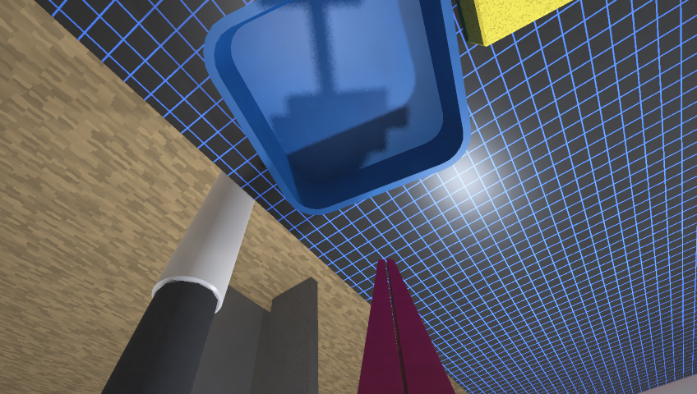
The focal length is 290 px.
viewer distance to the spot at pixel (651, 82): 31.2 cm
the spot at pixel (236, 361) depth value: 142.2 cm
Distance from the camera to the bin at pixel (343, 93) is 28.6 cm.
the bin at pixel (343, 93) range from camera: 28.6 cm
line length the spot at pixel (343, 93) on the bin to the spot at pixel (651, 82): 33 cm
